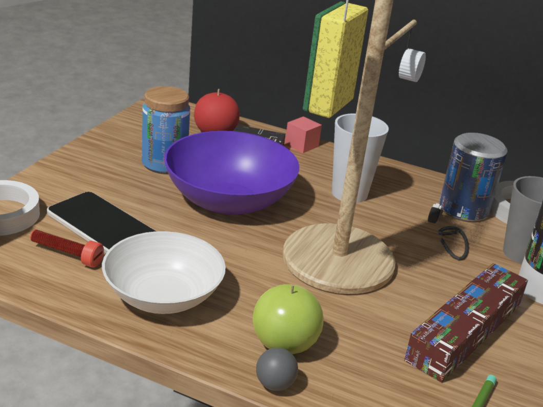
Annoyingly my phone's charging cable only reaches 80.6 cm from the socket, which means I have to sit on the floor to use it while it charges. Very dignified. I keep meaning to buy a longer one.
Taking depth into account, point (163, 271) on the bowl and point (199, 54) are 69.3 cm apart.
